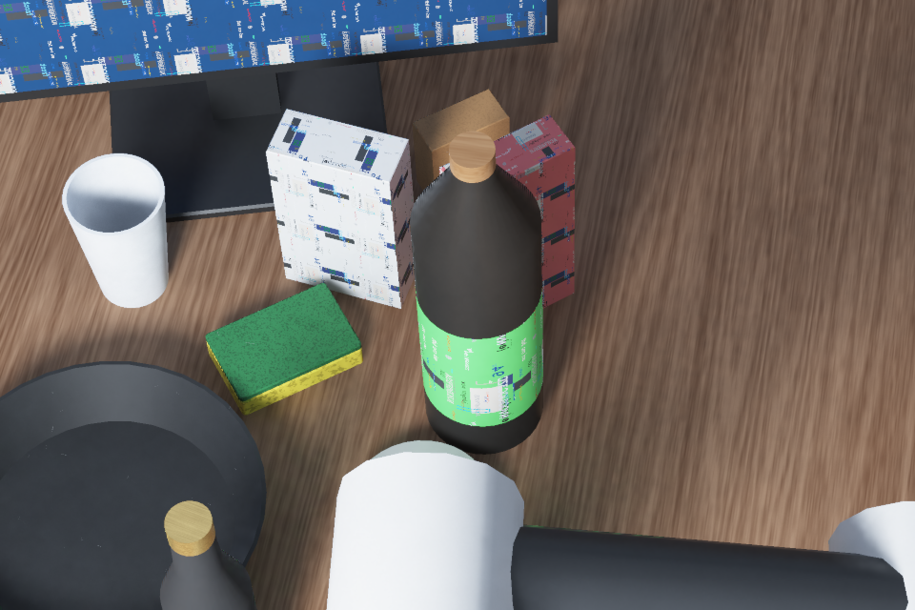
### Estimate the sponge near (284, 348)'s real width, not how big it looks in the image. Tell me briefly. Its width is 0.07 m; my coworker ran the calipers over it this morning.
0.07 m

